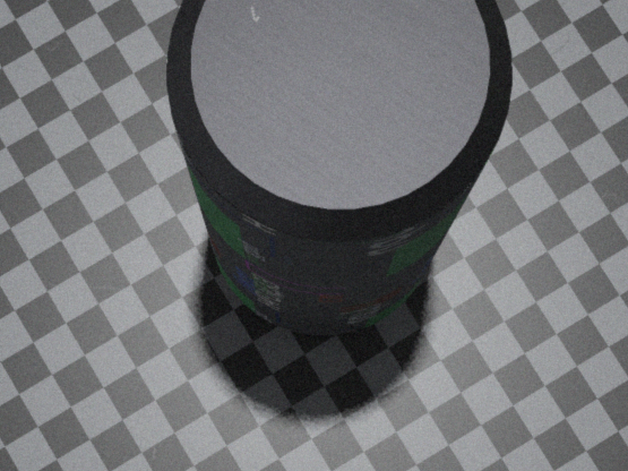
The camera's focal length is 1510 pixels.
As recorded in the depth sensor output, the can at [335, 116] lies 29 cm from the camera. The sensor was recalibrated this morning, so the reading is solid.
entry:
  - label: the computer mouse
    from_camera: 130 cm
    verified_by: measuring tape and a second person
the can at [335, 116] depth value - 29 cm
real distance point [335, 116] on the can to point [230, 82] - 2 cm
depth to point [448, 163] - 29 cm
